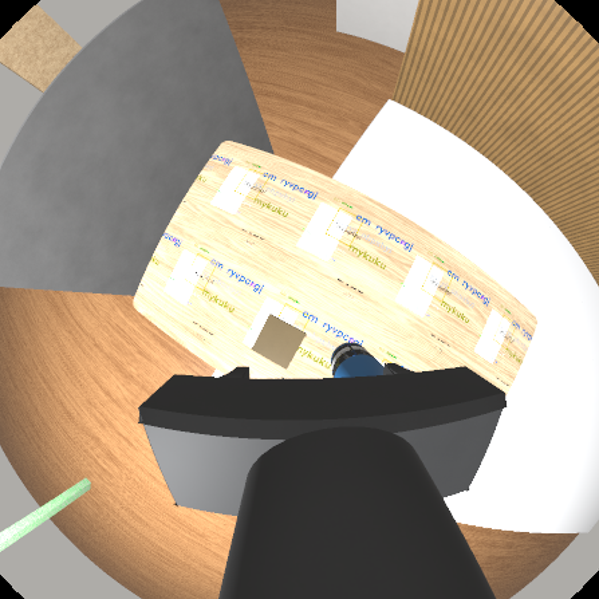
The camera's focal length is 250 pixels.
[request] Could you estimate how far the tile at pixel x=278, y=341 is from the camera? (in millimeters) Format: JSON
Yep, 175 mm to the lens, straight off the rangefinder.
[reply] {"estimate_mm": 175}
